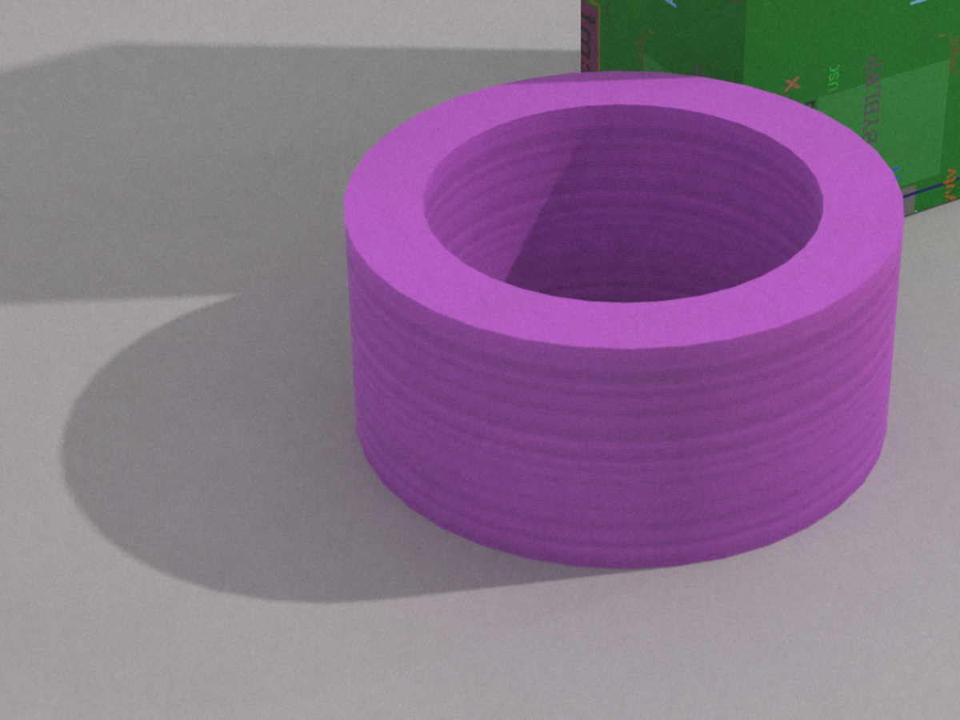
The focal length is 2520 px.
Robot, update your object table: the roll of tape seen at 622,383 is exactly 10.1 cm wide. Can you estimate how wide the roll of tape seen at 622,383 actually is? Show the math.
Real span: about 10.1 cm (your figure)
So the width is 10.1 cm.
